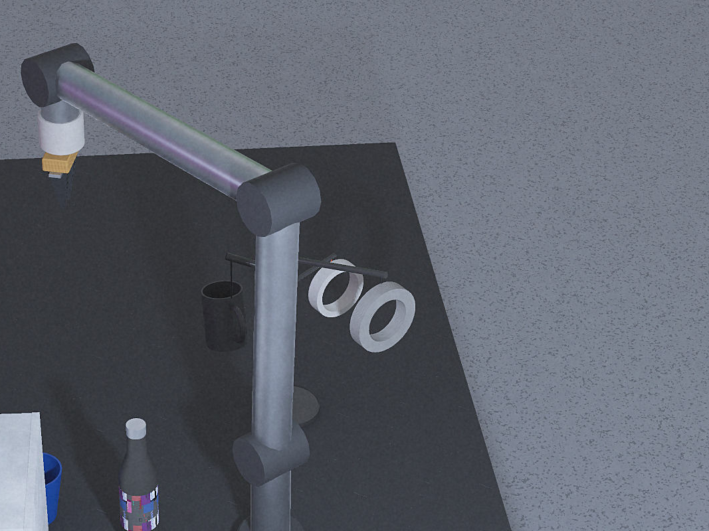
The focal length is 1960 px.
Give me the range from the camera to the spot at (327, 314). 3.27 m
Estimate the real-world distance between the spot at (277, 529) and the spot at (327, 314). 0.42 m
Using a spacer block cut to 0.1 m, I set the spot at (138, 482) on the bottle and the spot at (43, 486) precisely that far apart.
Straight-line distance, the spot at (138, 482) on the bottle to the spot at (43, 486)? 0.1 m
